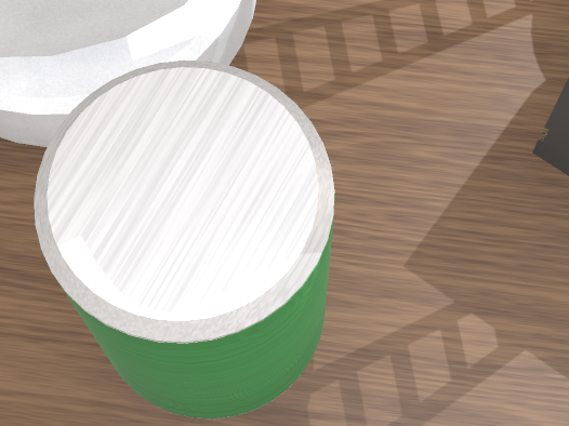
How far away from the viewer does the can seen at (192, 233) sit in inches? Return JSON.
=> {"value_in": 11}
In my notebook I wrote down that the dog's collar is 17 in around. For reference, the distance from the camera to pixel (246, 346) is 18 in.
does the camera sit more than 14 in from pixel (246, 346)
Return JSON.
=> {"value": true}
